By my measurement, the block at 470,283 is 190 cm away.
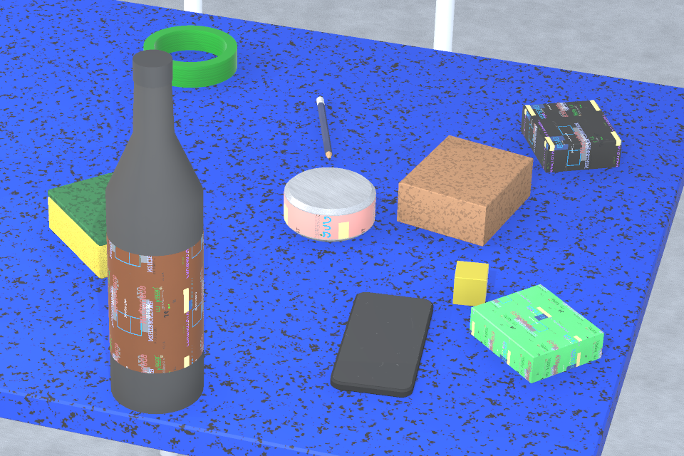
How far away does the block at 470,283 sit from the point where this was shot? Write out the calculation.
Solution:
Depth ≈ 190.0 cm (your figure)
Answer: 190.0 cm
